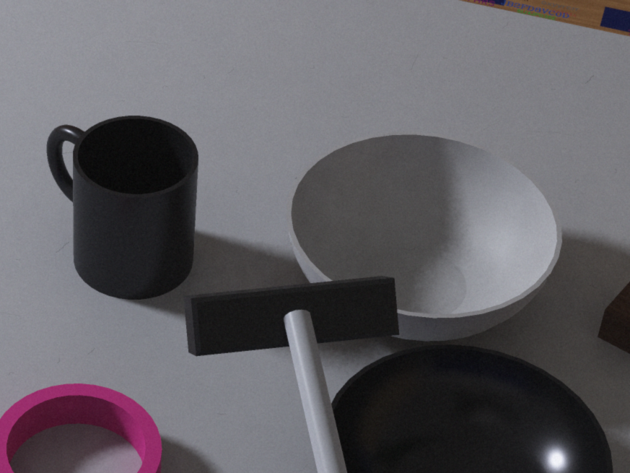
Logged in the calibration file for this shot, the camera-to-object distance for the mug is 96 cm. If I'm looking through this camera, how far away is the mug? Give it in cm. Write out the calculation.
Distance = 96.0 cm (from the question)
No estimate is needed, so the answer is 96.0 cm.
